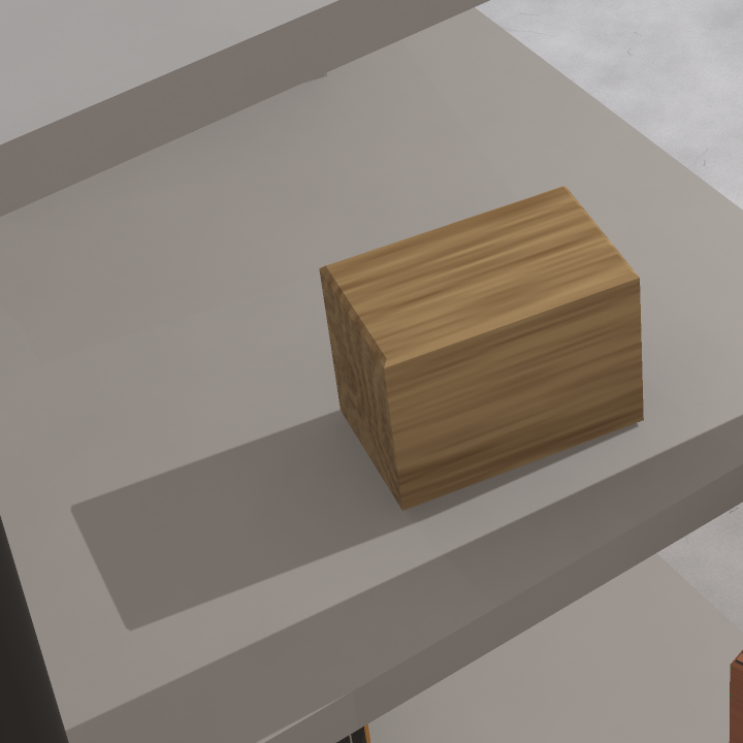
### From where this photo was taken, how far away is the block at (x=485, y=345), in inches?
21.5 in

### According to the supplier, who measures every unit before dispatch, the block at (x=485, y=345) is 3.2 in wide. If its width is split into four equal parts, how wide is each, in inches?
0.8 in

